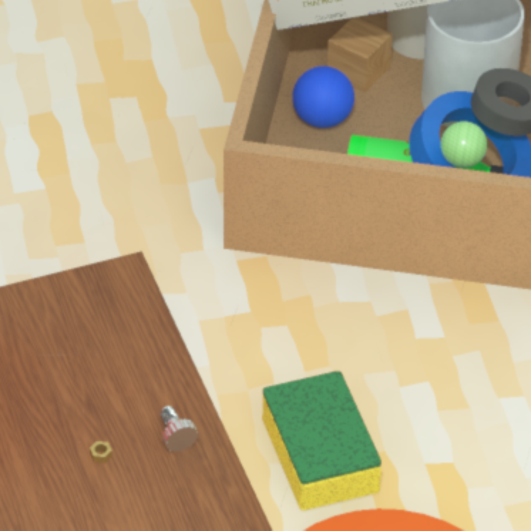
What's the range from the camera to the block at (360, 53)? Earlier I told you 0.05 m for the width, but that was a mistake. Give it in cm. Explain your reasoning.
Actual size: about 5.8 cm
Edges: (337, 32), (385, 70)
Size in pixels = sqrt((385 - 337)^2 + (70 - 32)^2) = 61 px
Focal length: about 2880 px
Depth = focal length * actual size / size in pixels = 2880 * 5.8 / 61 = 273.8 cm
